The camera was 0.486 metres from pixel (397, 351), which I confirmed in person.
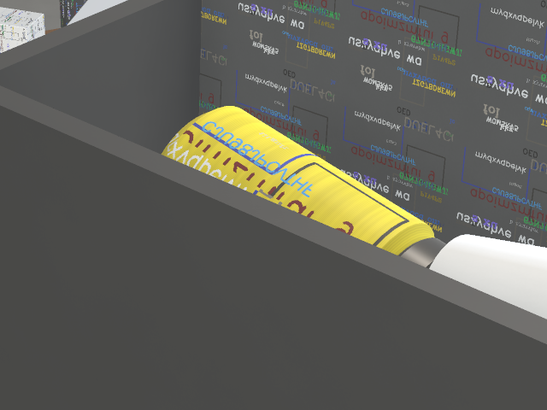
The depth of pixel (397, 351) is 0.486 metres.
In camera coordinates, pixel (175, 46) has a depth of 0.668 metres.
